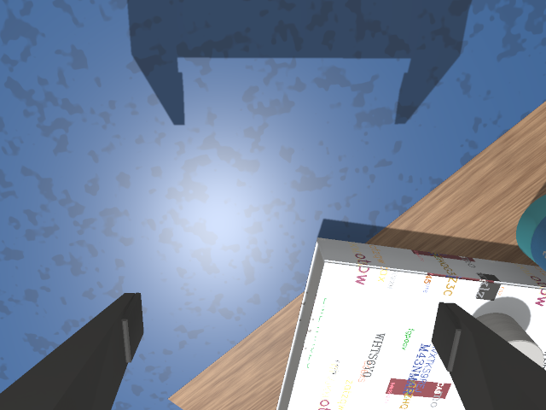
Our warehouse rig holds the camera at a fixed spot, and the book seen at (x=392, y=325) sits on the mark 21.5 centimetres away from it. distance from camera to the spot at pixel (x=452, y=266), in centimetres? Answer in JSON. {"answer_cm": 21.6}
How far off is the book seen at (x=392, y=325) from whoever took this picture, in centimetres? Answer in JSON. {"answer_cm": 21.5}
